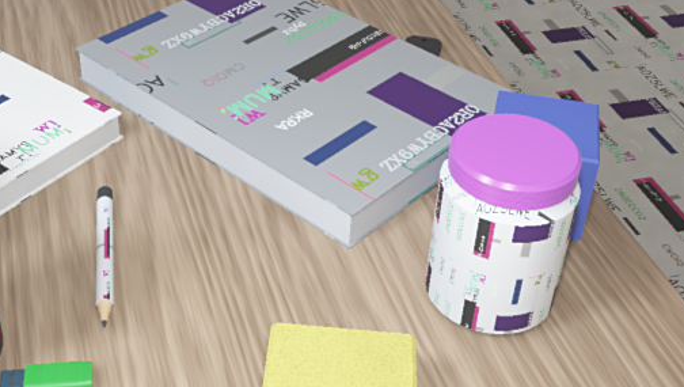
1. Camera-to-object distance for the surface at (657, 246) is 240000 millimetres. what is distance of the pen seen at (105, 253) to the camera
about 560 millimetres
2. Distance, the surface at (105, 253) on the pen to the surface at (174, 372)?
about 88 millimetres
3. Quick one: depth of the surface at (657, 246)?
That 240000 millimetres doesn't fit this picture. I'd estimate 1936 millimetres.
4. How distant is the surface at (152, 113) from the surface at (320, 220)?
about 147 millimetres
